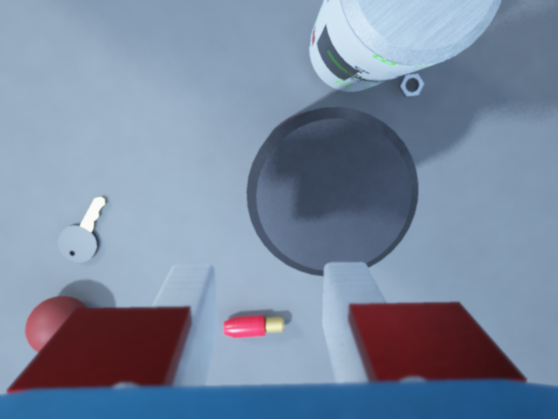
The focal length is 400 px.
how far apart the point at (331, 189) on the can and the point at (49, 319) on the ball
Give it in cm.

21.2 cm

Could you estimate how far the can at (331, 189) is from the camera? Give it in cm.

14.9 cm

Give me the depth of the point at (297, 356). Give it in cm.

30 cm

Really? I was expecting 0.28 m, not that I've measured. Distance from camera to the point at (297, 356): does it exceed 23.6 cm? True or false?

true

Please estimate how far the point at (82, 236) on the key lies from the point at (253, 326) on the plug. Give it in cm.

13.4 cm

